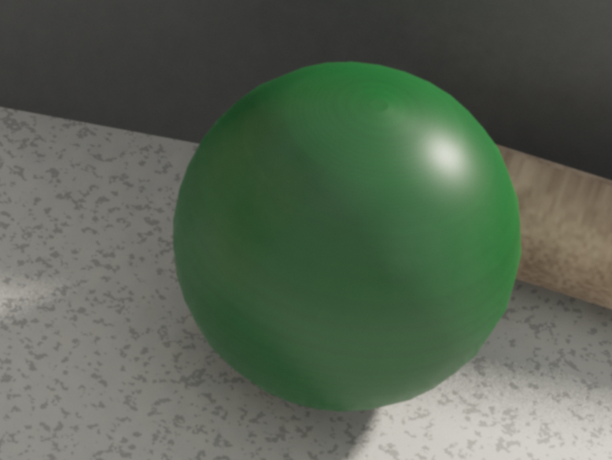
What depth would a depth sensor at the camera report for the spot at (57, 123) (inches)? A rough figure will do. It's about 29 in away.
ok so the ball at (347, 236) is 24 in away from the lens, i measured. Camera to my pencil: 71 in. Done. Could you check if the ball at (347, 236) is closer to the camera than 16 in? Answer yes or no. No.
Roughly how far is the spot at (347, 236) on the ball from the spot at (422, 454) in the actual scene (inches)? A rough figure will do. I get 2 in.
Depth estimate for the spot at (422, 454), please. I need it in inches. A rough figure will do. The depth is 26 in.
